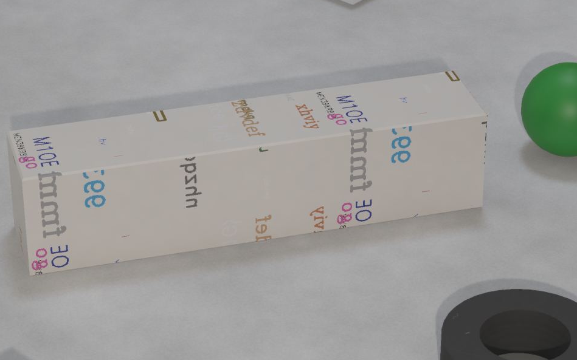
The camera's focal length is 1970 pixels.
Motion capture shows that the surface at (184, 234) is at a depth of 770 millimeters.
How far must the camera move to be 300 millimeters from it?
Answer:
470 millimeters
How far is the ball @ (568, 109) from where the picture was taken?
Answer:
814 millimeters
